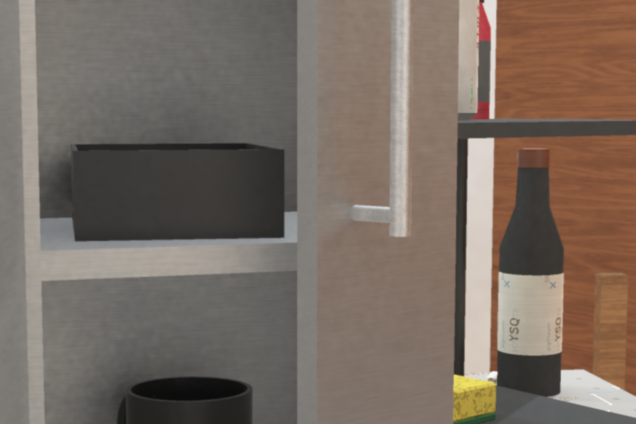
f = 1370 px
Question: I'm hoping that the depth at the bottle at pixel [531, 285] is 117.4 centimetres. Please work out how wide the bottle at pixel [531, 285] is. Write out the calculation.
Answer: Depth ≈ 127.8 cm
Endpoints: (499, 271), (563, 273)
Size in pixels = √((563 − 499)² + (273 − 271)²) = 64 px
True size = depth × size in pixels ÷ focal length = 127.8 × 64 ÷ 1370 = 6.0 cm
